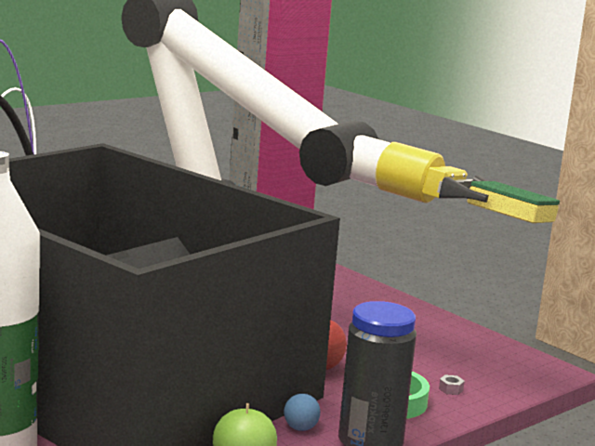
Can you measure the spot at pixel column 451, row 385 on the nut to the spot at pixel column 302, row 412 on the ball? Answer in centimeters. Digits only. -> 22.4
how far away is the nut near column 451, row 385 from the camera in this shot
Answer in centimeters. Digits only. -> 138
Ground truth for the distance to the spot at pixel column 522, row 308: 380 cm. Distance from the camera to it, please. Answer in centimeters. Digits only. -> 380
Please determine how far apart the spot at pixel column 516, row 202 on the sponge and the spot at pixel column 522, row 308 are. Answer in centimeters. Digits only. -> 252
